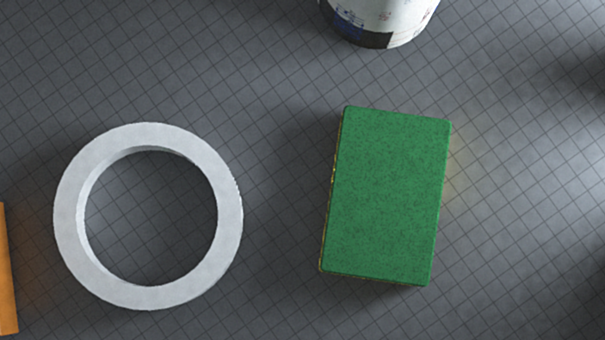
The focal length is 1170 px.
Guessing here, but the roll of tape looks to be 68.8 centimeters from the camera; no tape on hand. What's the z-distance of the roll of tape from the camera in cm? Roughly 62.6 centimeters
